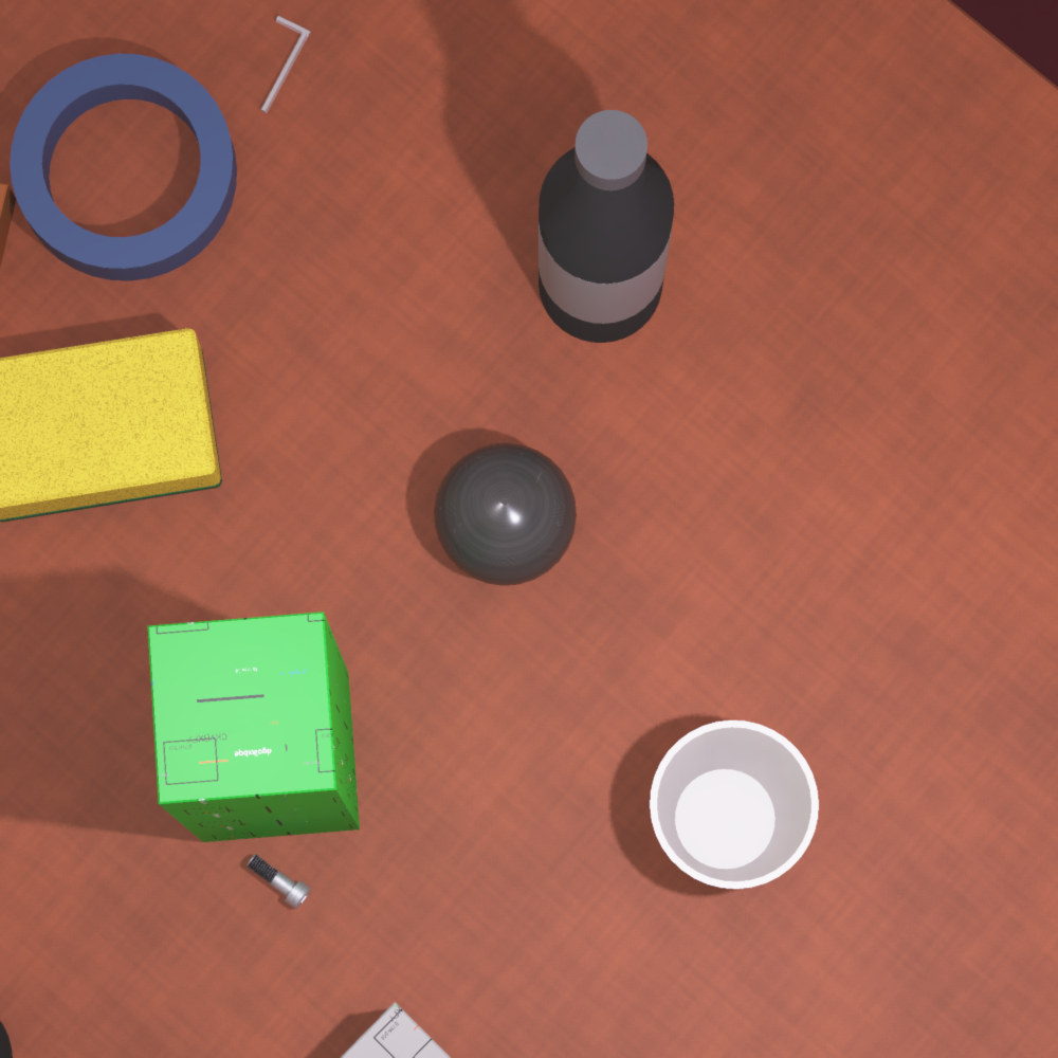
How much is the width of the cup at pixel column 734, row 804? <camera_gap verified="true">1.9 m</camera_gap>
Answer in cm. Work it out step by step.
Depth ≈ 190.0 cm, as given
Opposite edges: (659, 841), (809, 767)
Size in pixels = sqrt((809 - 659)^2 + (841 - 767)^2) = 167 px
Focal length ≈ 3350 px
Real size = depth * size in pixels / focal length = 190.0 * 167 / 3350 = 9.5 cm
